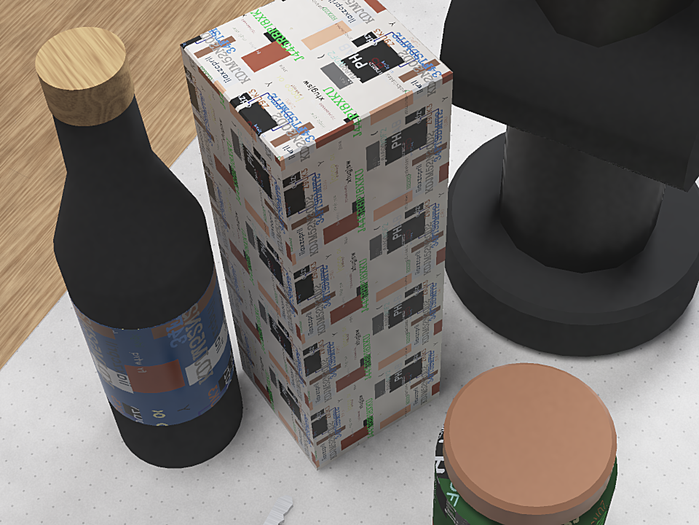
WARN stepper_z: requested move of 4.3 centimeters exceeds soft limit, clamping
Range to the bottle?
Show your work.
True size ~ 5.8 cm
Endpoints: (61, 272), (205, 221)
Apparent size = sqrt((205 - 61)**2 + (272 - 221)**2) = 153 px
Focal length ~ 1240 px
Distance = focal length * true size / apparent size = 1240 * 5.8 / 153 = 47.0 cm
